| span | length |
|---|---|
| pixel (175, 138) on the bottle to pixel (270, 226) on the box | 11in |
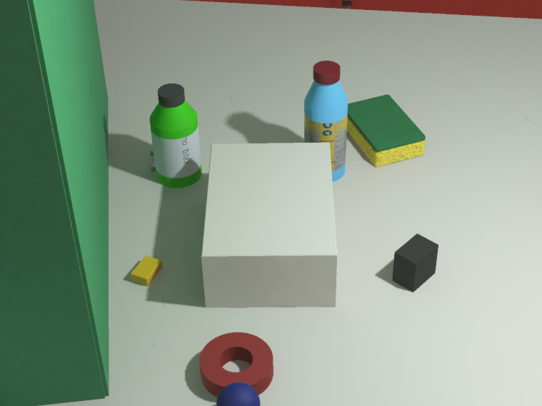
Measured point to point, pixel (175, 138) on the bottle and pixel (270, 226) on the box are 11in apart.
